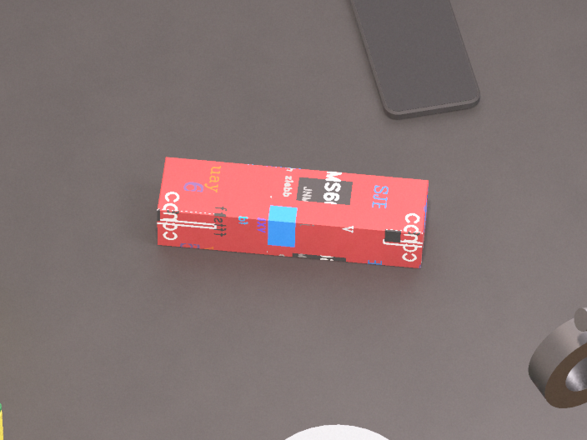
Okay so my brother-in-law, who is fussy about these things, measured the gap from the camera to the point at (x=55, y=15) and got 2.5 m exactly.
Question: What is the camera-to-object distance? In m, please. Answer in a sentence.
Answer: The point at (x=55, y=15) has a depth from the camera of 2.5 m.

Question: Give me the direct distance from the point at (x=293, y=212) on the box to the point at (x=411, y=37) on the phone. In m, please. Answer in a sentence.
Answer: A string stretched from the point at (x=293, y=212) on the box to the point at (x=411, y=37) on the phone would measure 0.16 m.

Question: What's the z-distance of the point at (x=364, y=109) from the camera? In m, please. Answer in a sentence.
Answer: Along the camera's viewing axis, the point at (x=364, y=109) is 2.46 m out.

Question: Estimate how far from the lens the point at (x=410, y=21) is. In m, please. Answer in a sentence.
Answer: In camera coordinates, the point at (x=410, y=21) has a depth of 2.49 m.

